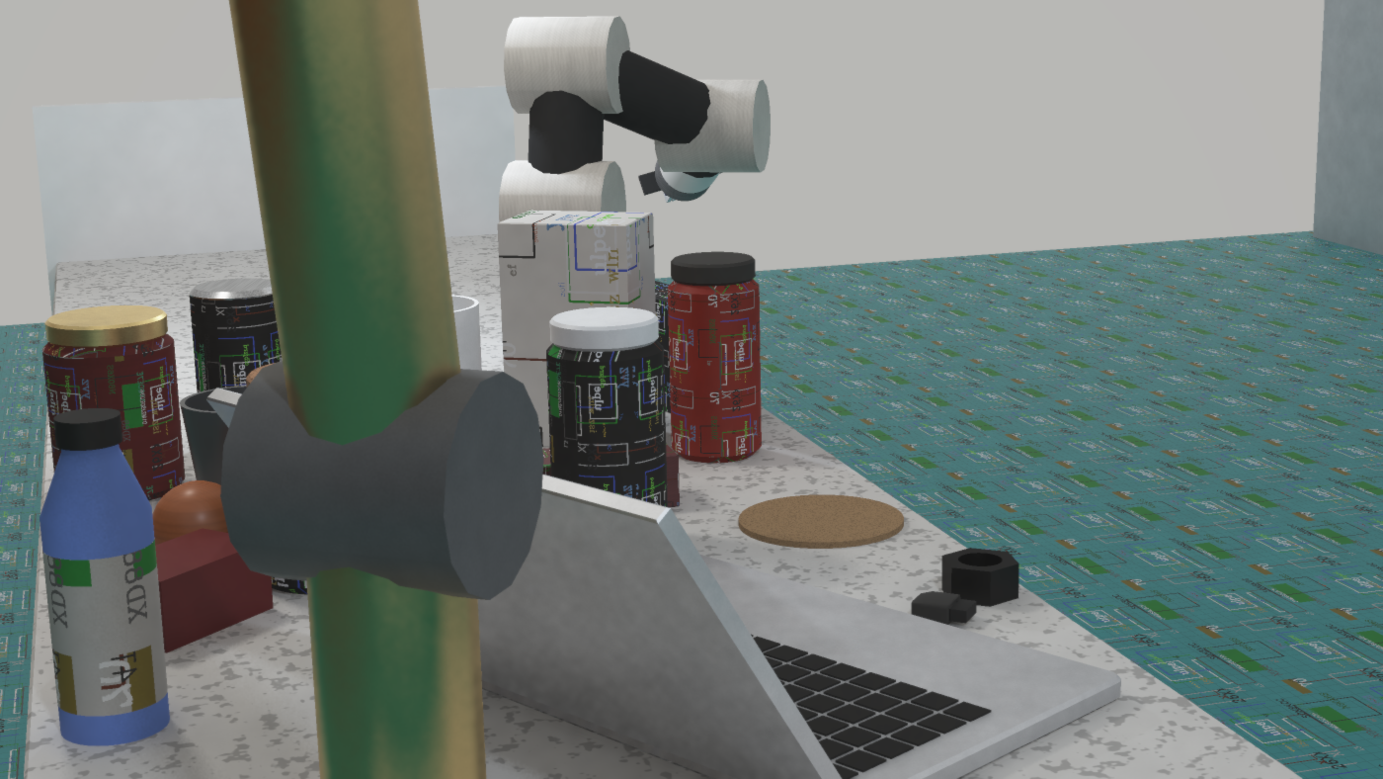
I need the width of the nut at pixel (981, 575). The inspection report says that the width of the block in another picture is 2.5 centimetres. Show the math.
Depth ≈ 111.7 cm
Edges: (942, 575), (1018, 578)
Size in pixels = √((1018 - 942)² + (578 - 575)²) = 76 px
Focal length ≈ 2010 px
Real size = depth · size in pixels / focal length = 111.7 · 76 / 2010 = 4.2 cm
